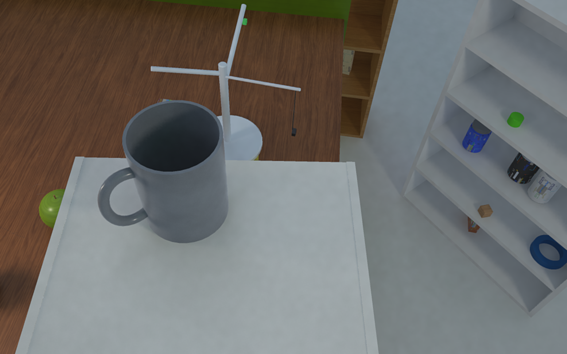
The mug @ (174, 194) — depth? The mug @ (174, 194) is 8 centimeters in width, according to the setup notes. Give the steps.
Real size = 8.0 cm (from the question)
Edge pixels: (125, 155), (226, 185)
Size in the image = √((226 − 125)² + (185 − 155)²) = 105 px
Focal length ≈ 500 px
Distance = focal length × real size ÷ size in the image = 500 × 8.0 ÷ 105 = 38.1 cm
